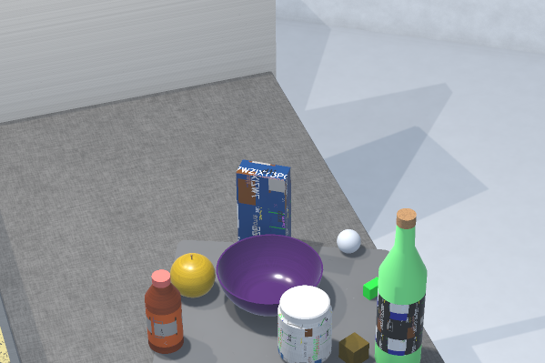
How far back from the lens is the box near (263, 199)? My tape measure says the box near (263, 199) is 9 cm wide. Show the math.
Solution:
True span ~ 9.0 cm (your figure)
Opposite edges: (237, 200), (290, 200)
Span in pixels = 290 - 237 = 53 px
Focal length ~ 1510 px
Depth = focal length * true span / span in pixels = 1510 * 9.0 / 53 = 256.4 cm
